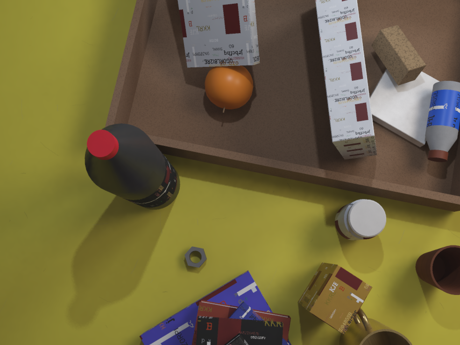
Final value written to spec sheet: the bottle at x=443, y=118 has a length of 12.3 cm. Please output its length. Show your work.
Real size ≈ 12.3 cm (your figure)
Answer: 12.3 cm
